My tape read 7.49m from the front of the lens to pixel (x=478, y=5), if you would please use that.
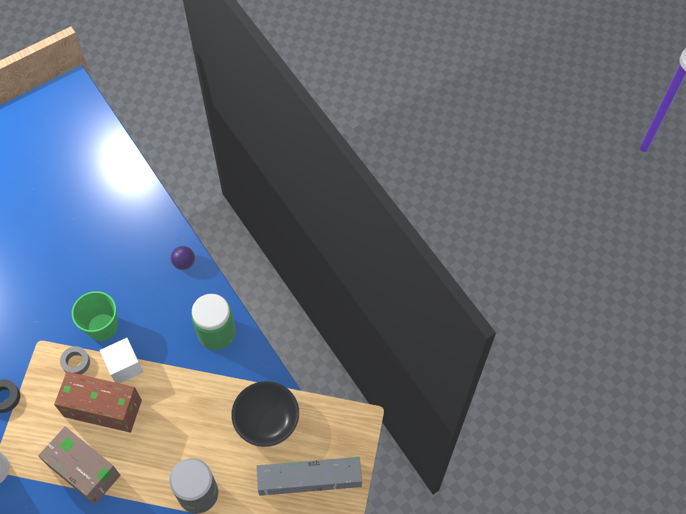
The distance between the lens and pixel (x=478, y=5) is 7.49m.
